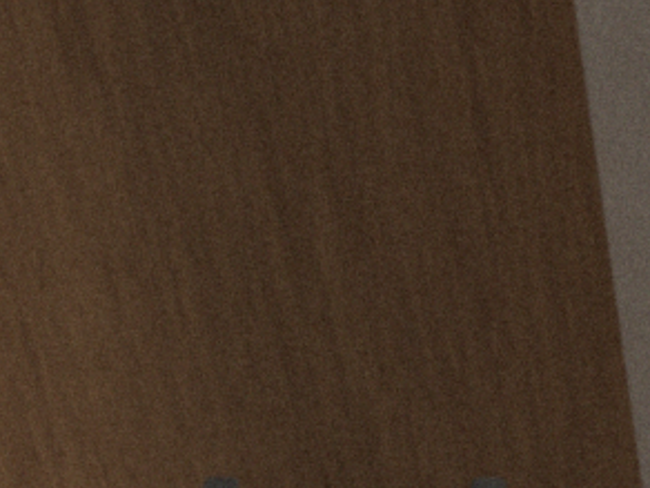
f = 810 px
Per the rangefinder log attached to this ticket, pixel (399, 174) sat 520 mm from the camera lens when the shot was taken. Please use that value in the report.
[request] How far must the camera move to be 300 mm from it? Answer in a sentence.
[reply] That would be 220 mm.
